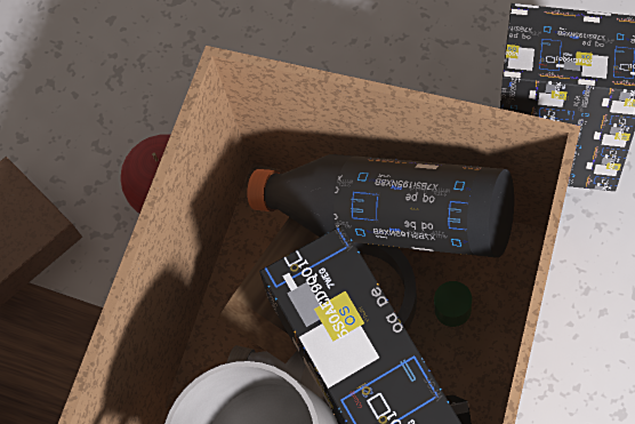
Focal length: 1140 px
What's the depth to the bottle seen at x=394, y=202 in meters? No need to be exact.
0.77 meters
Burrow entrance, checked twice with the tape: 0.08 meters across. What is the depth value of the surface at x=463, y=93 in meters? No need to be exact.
0.95 meters
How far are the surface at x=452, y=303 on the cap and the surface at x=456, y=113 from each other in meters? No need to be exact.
0.16 meters
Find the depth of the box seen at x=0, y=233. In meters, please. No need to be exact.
0.91 meters
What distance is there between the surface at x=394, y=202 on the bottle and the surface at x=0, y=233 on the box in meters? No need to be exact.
0.32 meters
